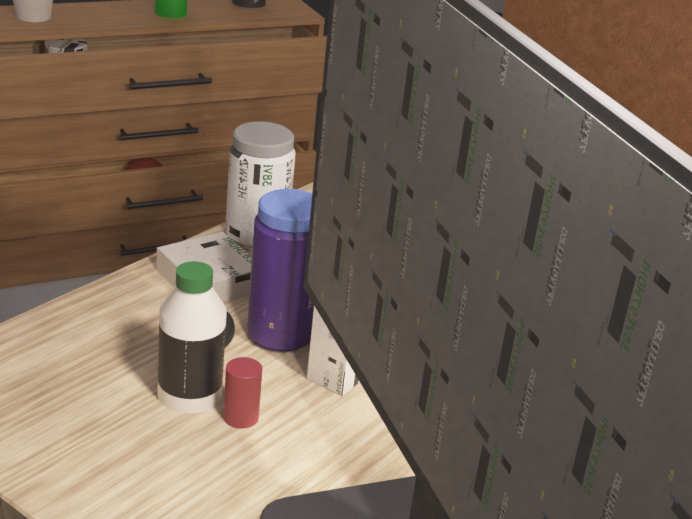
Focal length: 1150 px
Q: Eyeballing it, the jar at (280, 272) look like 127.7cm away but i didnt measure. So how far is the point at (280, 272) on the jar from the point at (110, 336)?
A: 17.5cm
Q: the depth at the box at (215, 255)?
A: 115.1cm
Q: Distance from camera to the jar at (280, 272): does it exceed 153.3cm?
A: No
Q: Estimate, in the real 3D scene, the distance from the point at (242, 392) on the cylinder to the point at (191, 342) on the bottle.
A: 5.8cm
